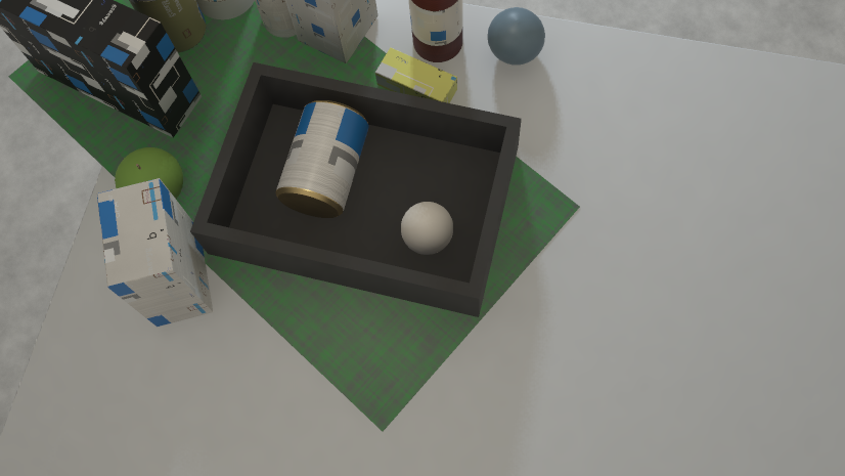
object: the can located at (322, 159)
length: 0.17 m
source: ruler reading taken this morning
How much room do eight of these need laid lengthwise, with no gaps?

1.36 m

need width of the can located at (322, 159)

0.1 m

